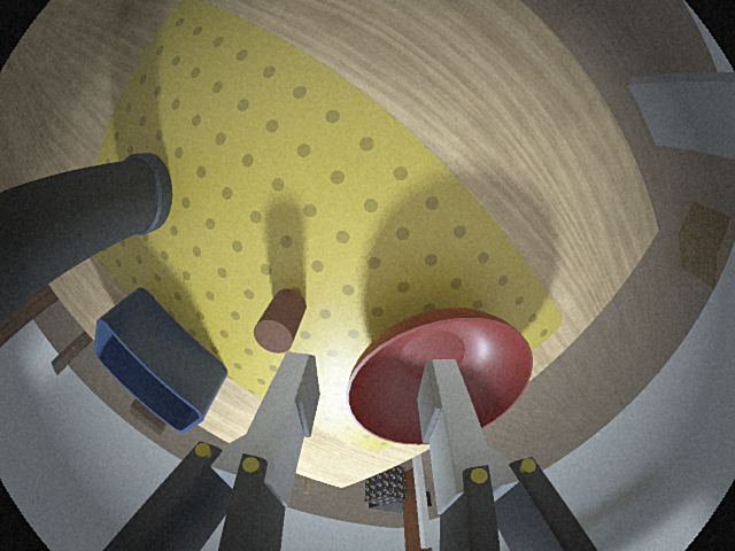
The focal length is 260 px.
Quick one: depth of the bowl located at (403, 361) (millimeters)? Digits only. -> 281
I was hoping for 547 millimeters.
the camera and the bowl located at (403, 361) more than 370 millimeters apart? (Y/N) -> N
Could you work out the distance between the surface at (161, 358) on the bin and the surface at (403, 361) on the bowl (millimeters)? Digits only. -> 283
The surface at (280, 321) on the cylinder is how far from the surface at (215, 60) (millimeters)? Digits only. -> 253
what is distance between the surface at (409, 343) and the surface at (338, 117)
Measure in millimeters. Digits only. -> 230
